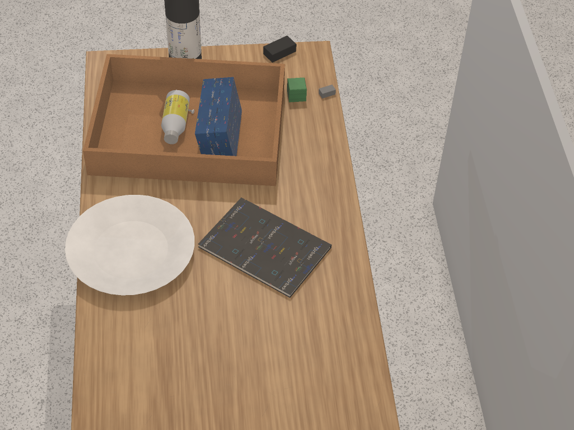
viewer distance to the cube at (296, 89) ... 240 centimeters
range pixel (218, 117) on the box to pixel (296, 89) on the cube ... 24 centimeters
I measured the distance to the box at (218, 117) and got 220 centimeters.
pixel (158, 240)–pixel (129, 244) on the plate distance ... 6 centimeters
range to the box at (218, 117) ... 220 centimeters
